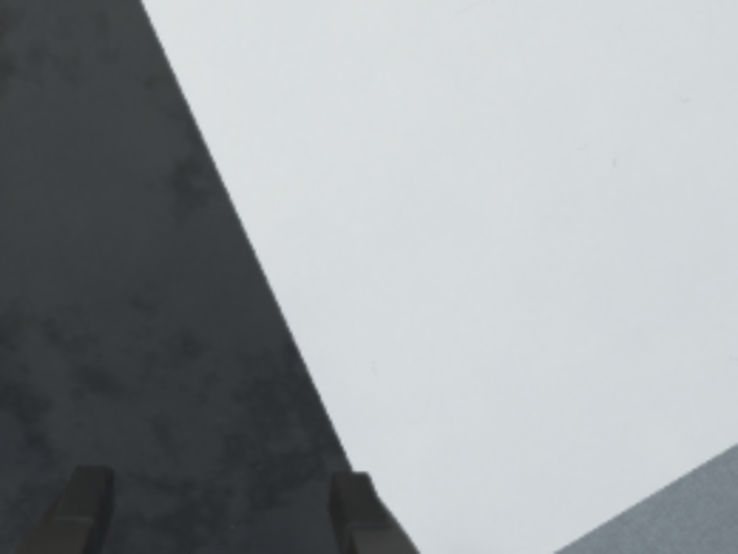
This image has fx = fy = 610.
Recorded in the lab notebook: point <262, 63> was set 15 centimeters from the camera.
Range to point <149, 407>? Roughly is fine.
16 centimeters
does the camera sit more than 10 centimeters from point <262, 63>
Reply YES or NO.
YES
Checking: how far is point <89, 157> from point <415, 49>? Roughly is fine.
8 centimeters
